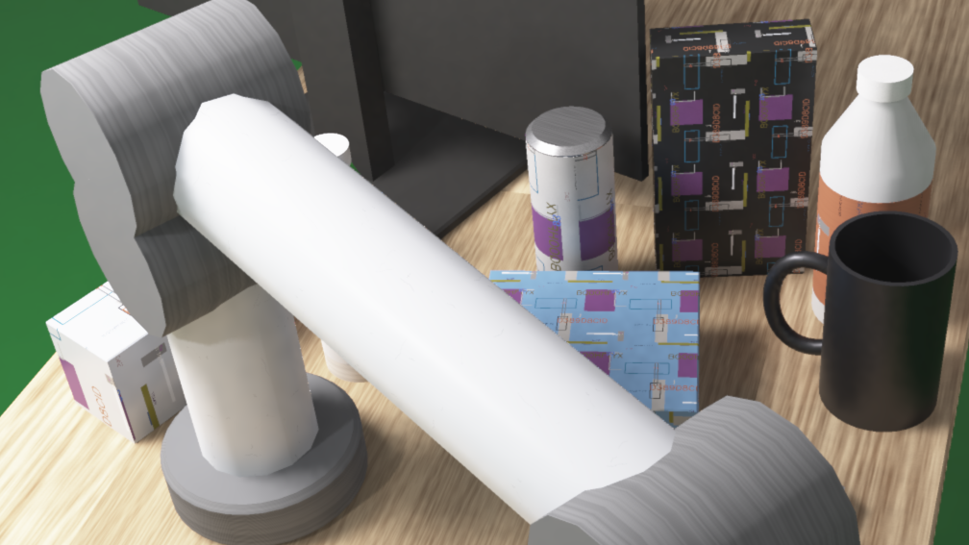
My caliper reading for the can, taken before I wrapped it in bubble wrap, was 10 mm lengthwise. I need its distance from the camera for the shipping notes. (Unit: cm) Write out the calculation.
10 mm can't be right, so I'll go by the picture.
Physical size: about 10.3 cm
Edge pixels: (568, 106), (574, 270)
Size in pixels = sqrt((574 - 568)^2 + (270 - 106)^2) = 164 px
Focal length: about 1450 px
Distance from the camera = focal length * physical size / size in pixels = 1450 * 10.3 / 164 = 91.1 cm
